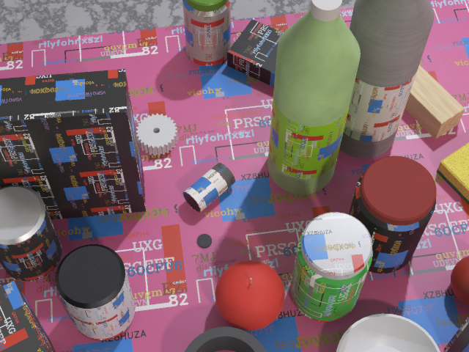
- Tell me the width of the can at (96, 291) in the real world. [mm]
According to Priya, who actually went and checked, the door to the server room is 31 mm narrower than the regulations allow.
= 71
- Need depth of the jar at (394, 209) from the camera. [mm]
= 840
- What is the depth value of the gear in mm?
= 1030
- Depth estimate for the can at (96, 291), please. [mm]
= 820
